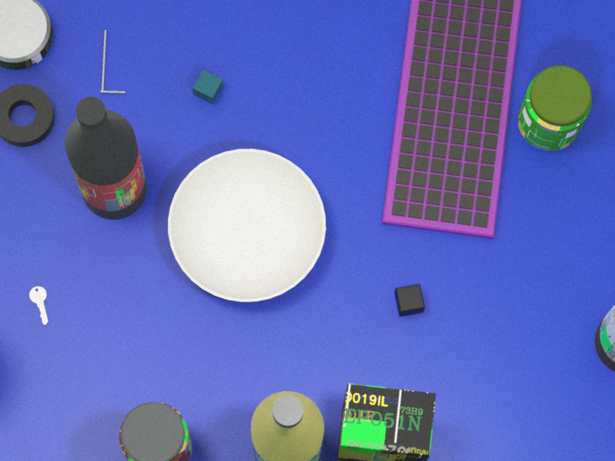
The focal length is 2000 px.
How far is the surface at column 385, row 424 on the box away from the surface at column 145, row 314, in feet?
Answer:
about 1.1 ft
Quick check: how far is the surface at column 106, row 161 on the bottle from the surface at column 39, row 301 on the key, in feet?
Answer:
about 0.8 ft
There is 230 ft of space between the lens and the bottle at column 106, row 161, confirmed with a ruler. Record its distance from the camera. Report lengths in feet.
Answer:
230 ft can't be right. It looks like about 6.9 ft.
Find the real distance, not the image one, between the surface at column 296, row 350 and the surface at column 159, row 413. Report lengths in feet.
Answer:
about 0.7 ft
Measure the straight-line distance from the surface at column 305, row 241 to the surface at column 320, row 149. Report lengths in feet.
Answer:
about 0.4 ft
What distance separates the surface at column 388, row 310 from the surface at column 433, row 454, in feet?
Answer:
about 0.6 ft
